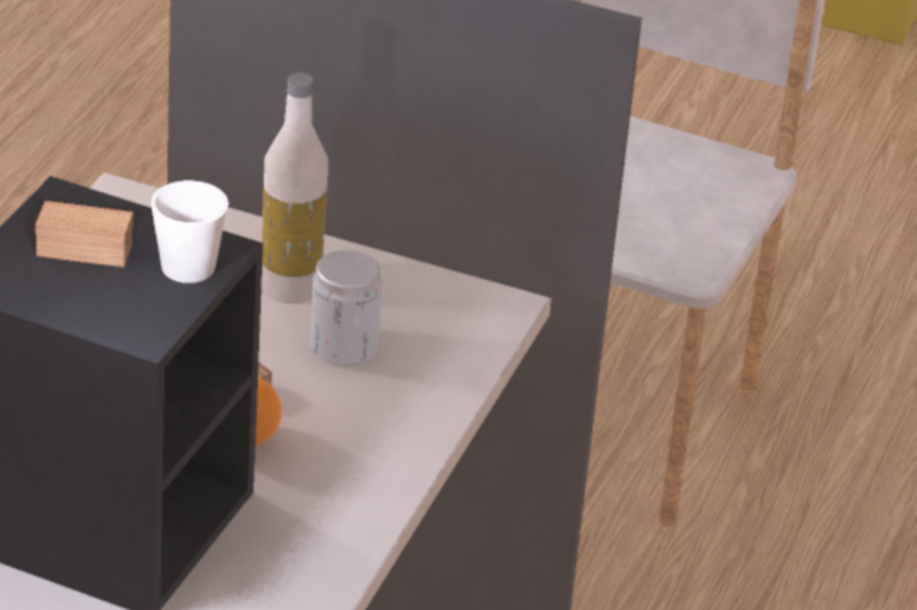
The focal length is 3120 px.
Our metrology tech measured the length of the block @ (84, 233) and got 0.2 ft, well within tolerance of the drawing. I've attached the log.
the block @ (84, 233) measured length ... 0.2 ft.
